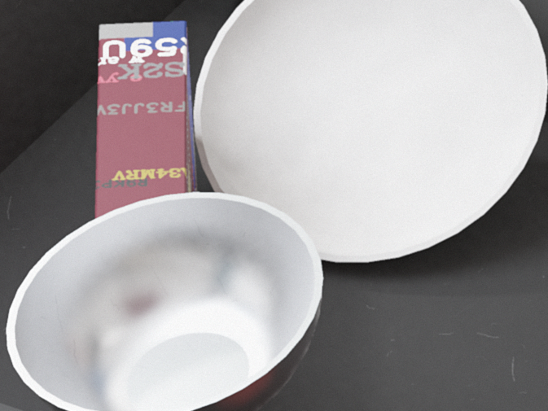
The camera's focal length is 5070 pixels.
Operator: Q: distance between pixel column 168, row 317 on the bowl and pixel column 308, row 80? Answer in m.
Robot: Around 0.24 meters.
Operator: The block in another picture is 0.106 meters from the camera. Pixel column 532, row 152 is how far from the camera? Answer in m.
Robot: The depth is 2.28 meters.
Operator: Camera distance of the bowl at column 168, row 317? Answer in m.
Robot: 2.07 meters or so.
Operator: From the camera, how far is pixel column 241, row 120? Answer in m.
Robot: Maybe 2.26 meters.
